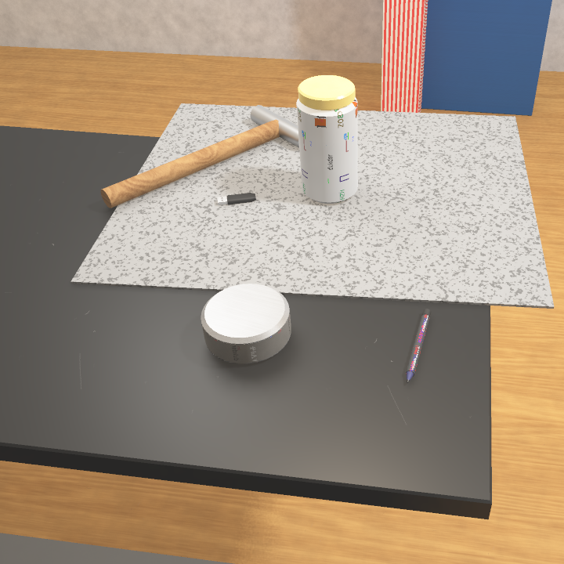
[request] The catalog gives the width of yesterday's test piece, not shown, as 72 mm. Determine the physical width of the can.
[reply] About 83 mm
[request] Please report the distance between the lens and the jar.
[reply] About 793 mm
